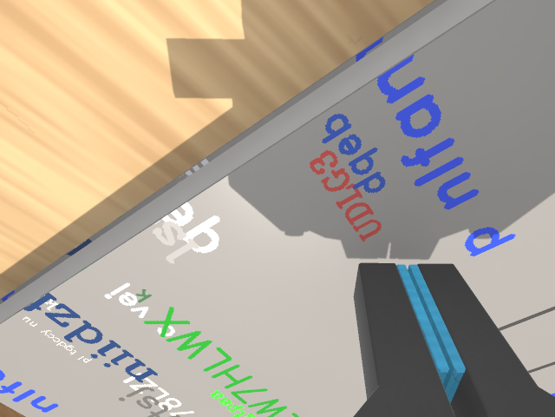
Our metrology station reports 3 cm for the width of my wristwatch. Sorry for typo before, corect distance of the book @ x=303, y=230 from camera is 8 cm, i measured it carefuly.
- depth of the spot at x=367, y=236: 8 cm
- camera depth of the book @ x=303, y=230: 8 cm
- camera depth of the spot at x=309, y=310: 9 cm
